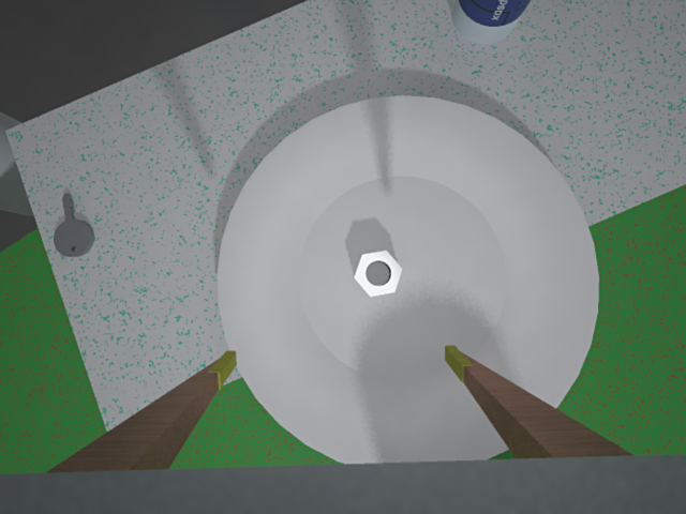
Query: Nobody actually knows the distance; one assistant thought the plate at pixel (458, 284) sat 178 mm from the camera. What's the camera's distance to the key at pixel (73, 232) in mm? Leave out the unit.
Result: 221
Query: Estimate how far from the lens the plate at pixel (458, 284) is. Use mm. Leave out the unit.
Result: 208
